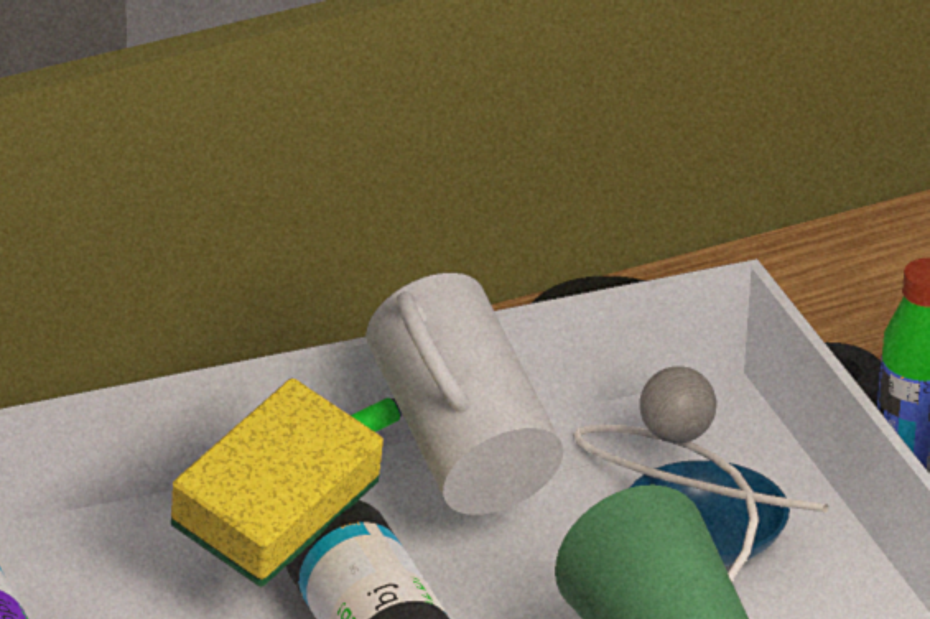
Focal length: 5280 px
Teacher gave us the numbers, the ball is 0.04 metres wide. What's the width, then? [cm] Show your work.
True span ≈ 4.0 cm (your figure)
So the width is 4.0 cm.
